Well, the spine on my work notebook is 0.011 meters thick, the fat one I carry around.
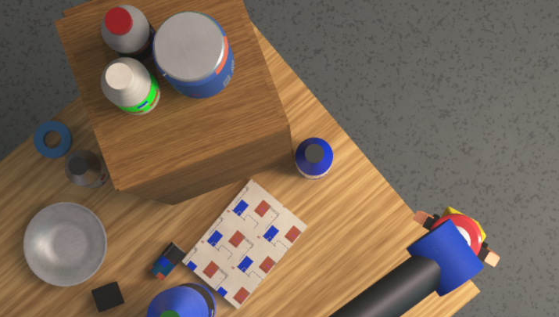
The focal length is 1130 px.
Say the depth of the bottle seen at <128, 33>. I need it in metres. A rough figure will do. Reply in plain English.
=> The z-distance from the camera to the bottle seen at <128, 33> is 1.3 meters.
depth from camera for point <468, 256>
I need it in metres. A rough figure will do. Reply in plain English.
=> Point <468, 256> is at a depth of 1.4 meters.
